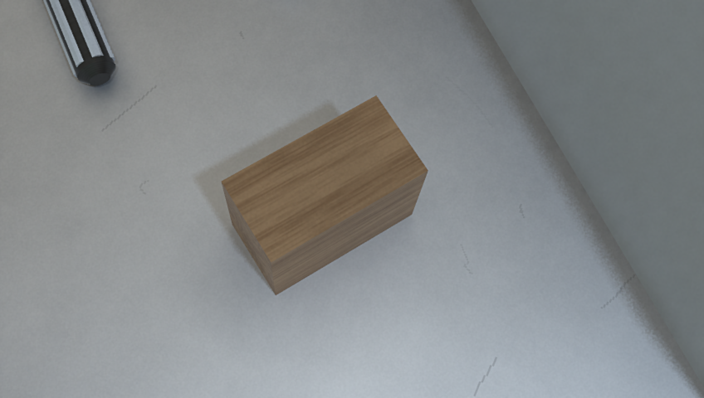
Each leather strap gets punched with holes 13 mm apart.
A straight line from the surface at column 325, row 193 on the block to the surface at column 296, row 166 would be 12 mm long.
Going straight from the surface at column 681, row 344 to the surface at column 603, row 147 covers 69 mm.
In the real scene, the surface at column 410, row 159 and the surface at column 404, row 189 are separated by 9 mm, point to point.
